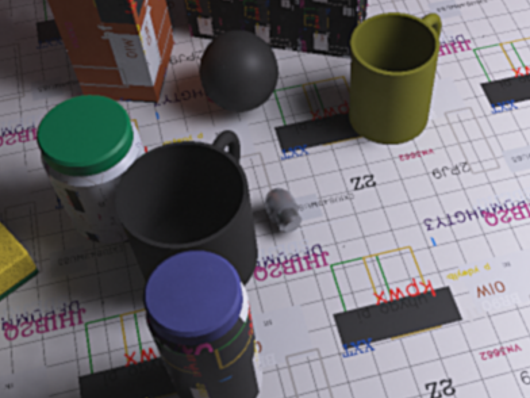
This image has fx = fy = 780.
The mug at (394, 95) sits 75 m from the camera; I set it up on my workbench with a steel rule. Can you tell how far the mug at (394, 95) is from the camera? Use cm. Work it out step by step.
75 m can't be right, so I'll go by the picture.
Physical size ≈ 6.6 cm
Edges: (351, 76), (435, 79)
Apparent size = sqrt((435 - 351)^2 + (79 - 76)^2) = 84 px
Distance = focal length * physical size / apparent size = 780 * 6.6 / 84 = 61.3 cm
